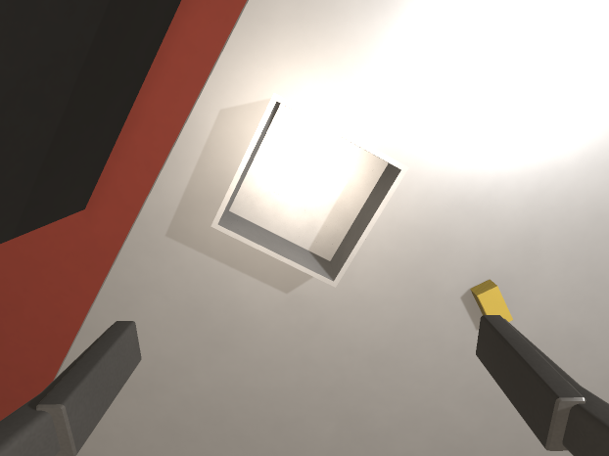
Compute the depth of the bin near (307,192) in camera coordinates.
roughly 41.4 cm

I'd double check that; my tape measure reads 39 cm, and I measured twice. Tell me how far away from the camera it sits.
39 cm

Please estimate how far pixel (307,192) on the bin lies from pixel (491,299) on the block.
roughly 24.2 cm

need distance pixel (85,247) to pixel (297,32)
roughly 109.8 cm

